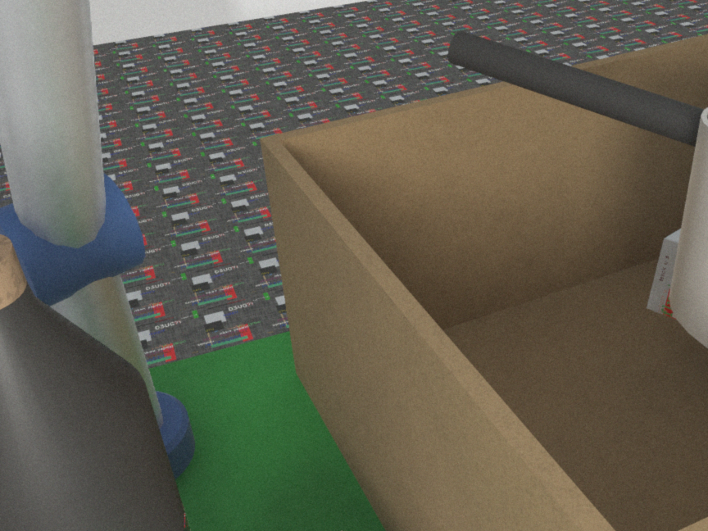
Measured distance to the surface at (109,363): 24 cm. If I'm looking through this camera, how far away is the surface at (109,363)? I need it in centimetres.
24
